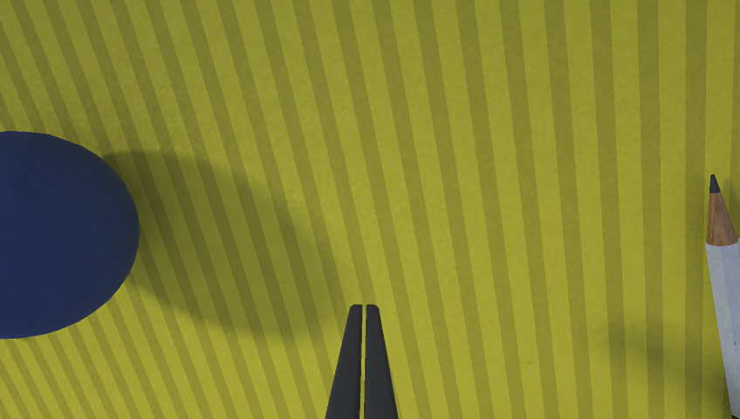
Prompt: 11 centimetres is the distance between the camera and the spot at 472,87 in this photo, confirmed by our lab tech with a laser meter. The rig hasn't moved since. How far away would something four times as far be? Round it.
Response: 44 centimetres

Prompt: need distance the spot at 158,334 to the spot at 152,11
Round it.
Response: 9 centimetres

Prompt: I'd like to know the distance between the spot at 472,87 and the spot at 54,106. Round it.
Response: 11 centimetres

